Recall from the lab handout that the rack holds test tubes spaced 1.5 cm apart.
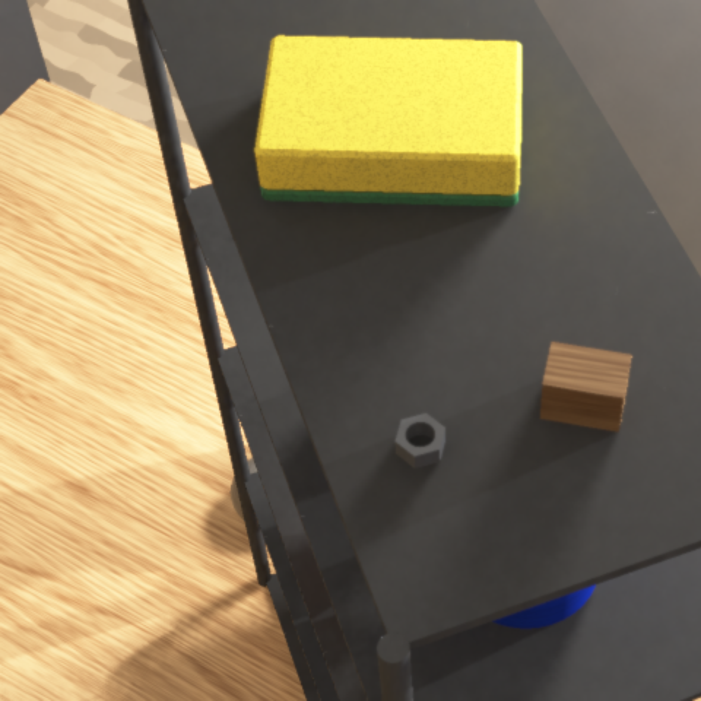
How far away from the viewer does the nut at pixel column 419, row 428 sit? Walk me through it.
Real size ≈ 1.7 cm
Opposite edges: (396, 441), (444, 441)
Apparent size = 444 - 396 = 48 px
Focal length ≈ 1570 px
Distance from the camera = focal length * real size / apparent size = 1570 * 1.7 / 48 = 55.6 cm
